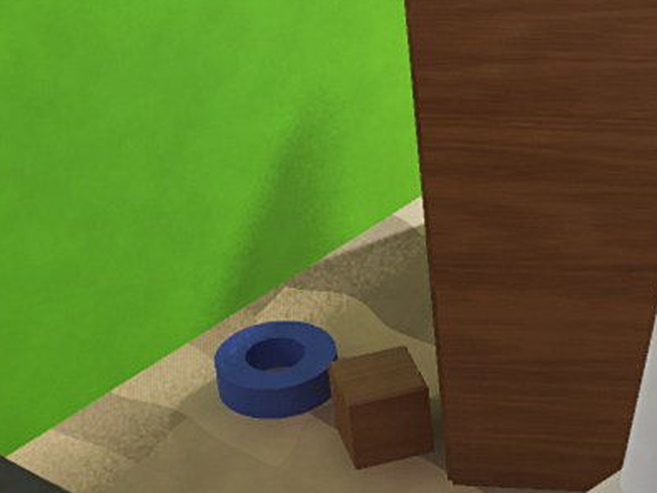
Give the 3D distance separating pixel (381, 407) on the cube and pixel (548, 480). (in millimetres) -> 91
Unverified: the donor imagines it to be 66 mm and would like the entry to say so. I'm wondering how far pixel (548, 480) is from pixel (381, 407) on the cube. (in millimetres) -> 91
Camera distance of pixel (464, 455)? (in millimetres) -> 1206
